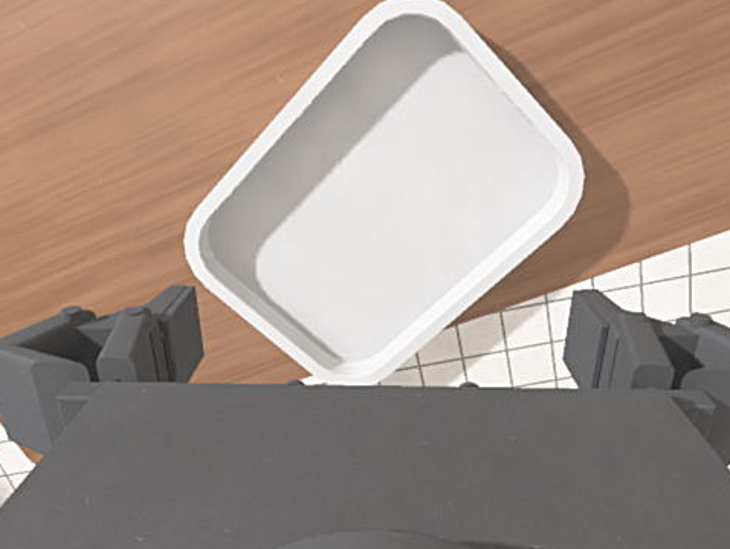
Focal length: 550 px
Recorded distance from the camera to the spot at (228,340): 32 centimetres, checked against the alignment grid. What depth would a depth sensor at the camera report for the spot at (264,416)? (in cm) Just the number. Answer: 10.3
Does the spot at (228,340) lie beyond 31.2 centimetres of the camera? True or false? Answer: True.
